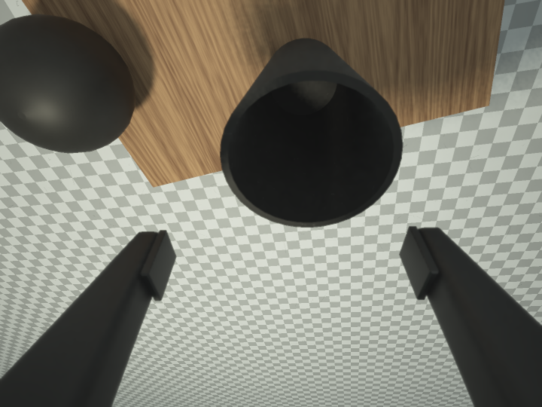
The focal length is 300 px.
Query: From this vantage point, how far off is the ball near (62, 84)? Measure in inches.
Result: roughly 5.1 inches
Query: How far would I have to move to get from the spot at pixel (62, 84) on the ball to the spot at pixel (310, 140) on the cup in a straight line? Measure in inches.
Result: roughly 4.8 inches
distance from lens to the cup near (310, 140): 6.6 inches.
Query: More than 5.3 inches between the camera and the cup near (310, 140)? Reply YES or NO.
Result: YES
